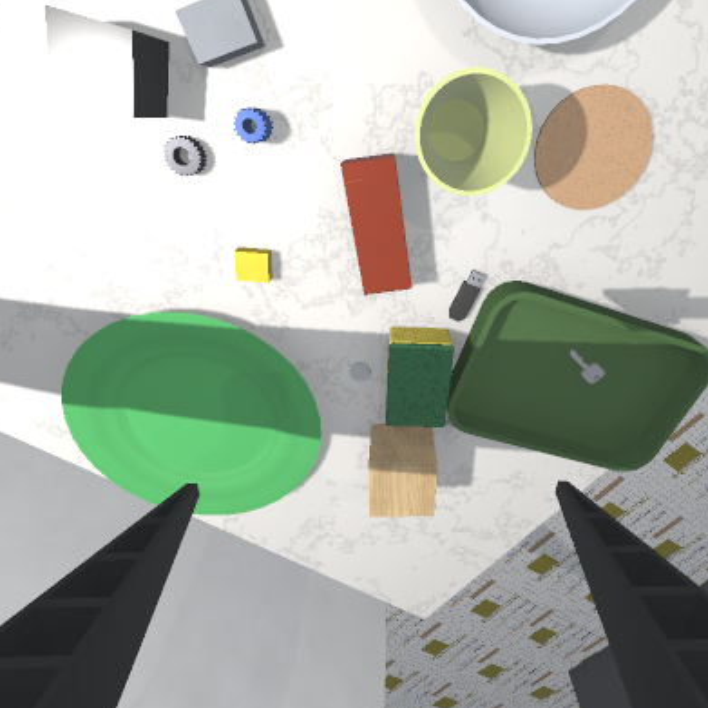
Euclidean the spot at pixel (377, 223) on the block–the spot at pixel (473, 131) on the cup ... 10.1 cm
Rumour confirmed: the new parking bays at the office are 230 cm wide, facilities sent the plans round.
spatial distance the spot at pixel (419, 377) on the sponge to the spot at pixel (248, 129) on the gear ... 23.7 cm
